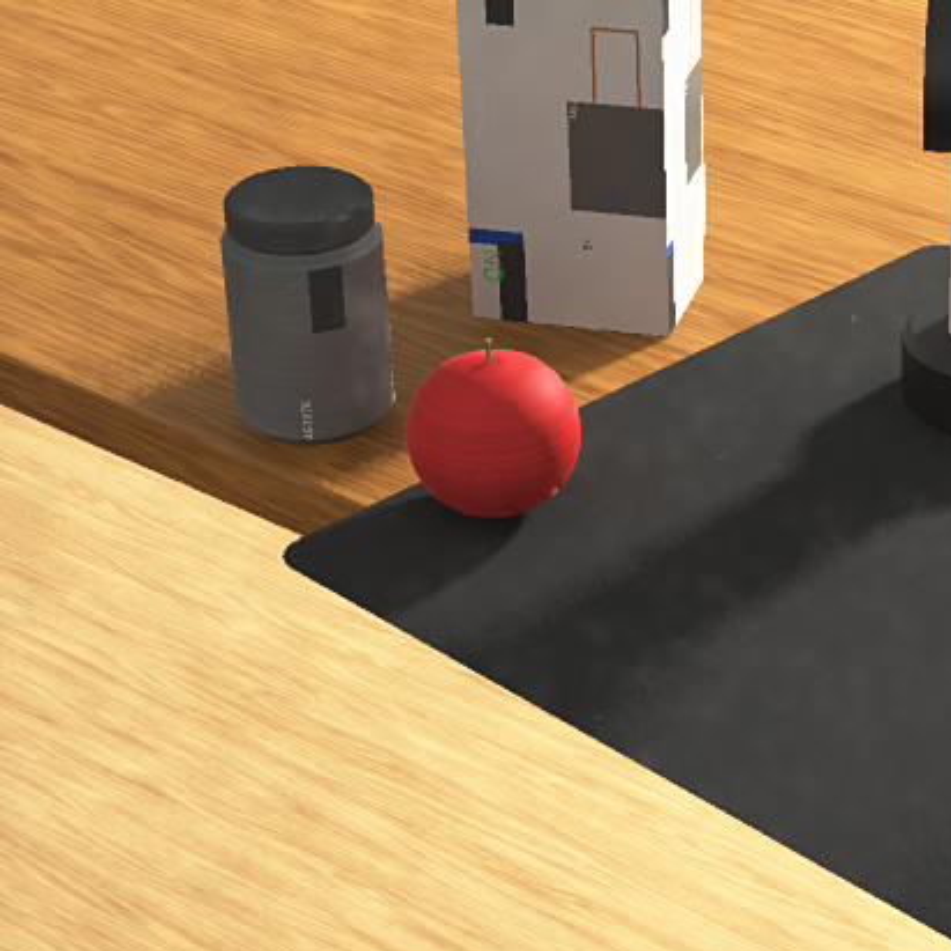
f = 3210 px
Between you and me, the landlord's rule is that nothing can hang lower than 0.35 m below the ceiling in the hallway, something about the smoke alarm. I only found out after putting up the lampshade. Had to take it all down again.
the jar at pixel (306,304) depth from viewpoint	1.37 m
